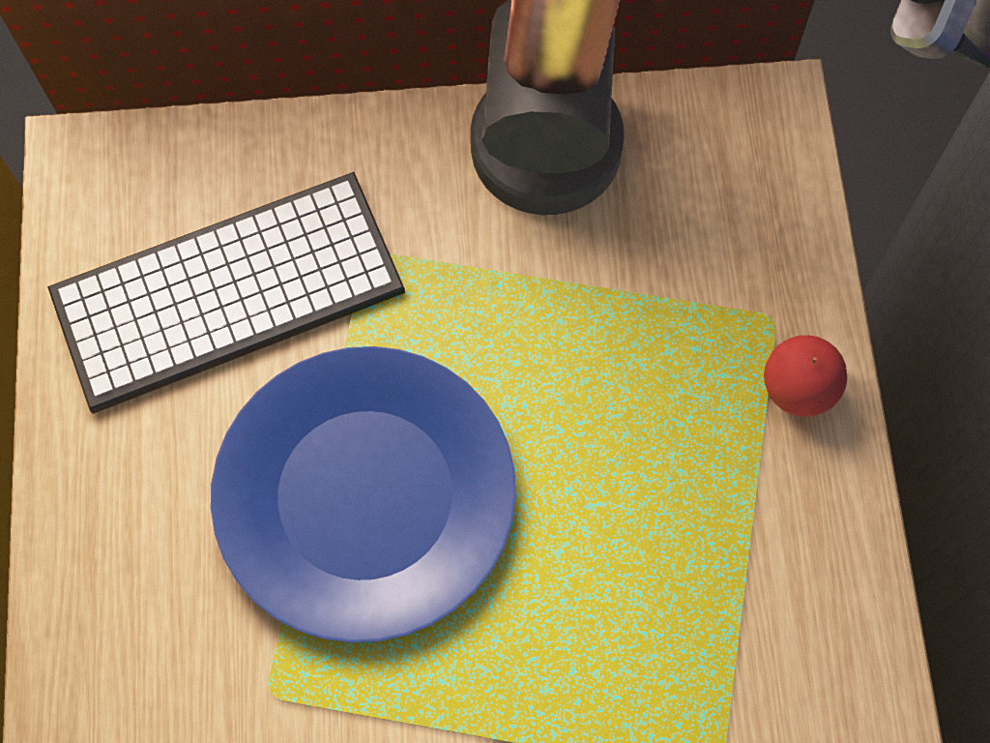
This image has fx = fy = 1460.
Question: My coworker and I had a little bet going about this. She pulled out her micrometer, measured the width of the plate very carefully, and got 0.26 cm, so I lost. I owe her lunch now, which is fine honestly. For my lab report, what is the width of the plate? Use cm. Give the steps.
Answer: 0.26 cm can't be right, so I'll go by the picture.
Distance from the camera ≈ 126.1 cm
Edges: (211, 494), (515, 494)
Span in pixels = 515 − 211 = 304 px
True span = distance from the camera × span in pixels ÷ focal length = 126.1 × 304 ÷ 1460 = 26.3 cm
